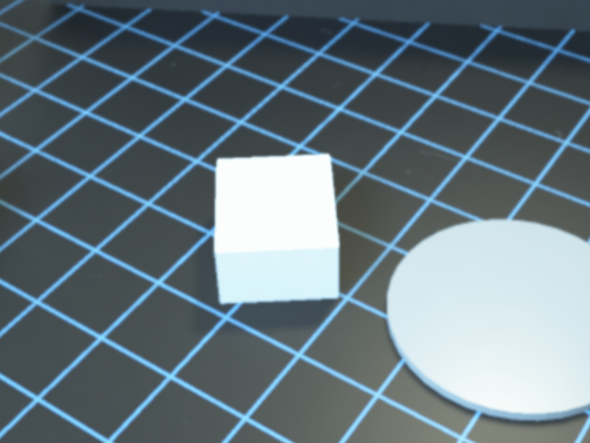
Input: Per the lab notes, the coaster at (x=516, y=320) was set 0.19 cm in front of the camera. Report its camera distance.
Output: Roughly 39.3 cm. The 0.19 cm figure must have the wrong number or unit.
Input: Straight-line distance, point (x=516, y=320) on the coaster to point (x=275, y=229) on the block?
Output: 9.6 cm.
